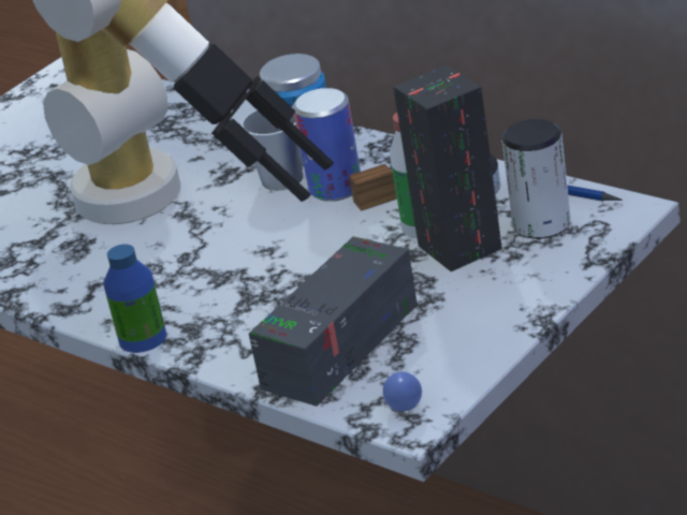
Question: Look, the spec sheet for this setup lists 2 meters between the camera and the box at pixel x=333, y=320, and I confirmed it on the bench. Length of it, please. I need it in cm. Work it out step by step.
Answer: Distance ≈ 200.0 cm (your figure)
Opposite edges: (262, 390), (404, 248)
Apparent size = √((404 − 262)² + (390 − 248)²) = 201 px
Focal length ≈ 1930 px
Real size = distance × apparent size ÷ focal length = 200.0 × 201 ÷ 1930 = 20.8 cm
